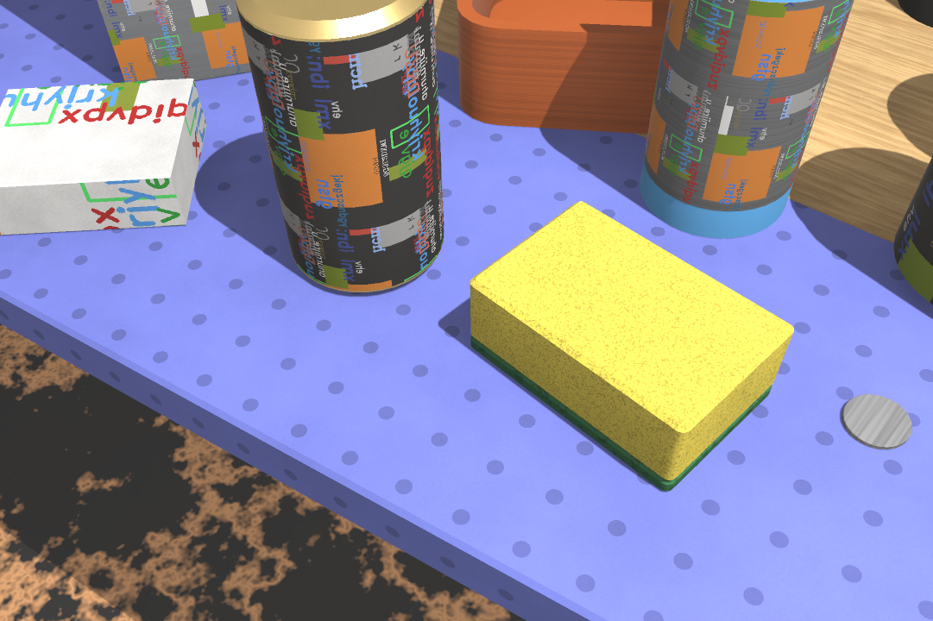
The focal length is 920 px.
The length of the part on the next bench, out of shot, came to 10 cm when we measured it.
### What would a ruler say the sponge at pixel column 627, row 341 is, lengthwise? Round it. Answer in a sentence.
The span of the sponge at pixel column 627, row 341 along its longest direction is 10 cm.

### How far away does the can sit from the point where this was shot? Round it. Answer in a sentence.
In camera coordinates, the can has a depth of 31 cm.

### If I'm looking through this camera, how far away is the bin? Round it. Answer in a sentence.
The distance from the camera to the bin is 41 cm.

